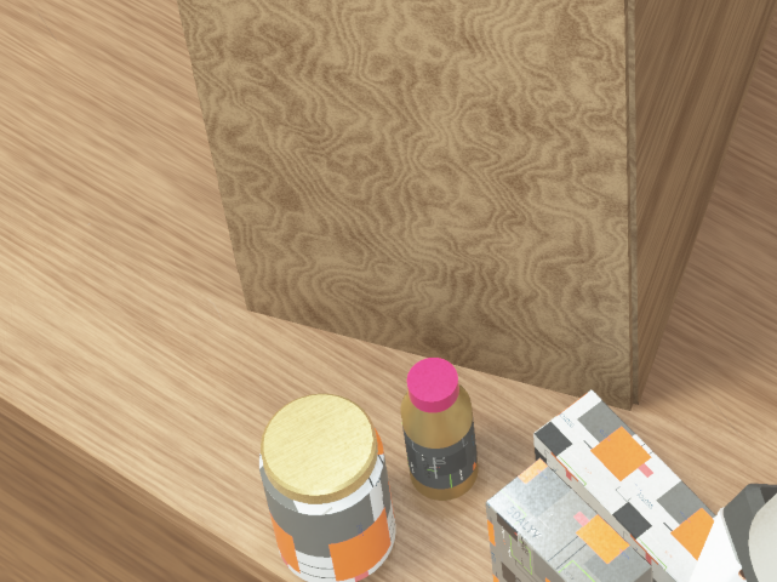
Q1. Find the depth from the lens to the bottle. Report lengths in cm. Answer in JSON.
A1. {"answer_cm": 160}

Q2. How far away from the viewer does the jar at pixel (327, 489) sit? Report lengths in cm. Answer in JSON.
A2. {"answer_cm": 153}

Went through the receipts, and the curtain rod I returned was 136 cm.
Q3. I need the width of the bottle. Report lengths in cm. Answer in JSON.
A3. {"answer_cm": 4}

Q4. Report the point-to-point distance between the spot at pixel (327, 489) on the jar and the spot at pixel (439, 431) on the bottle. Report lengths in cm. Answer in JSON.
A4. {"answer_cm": 9}

